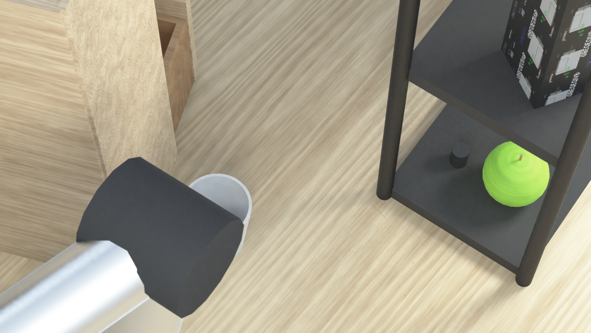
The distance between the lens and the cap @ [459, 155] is 148.3 cm.
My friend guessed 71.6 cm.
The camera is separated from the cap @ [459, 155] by 148.3 cm.
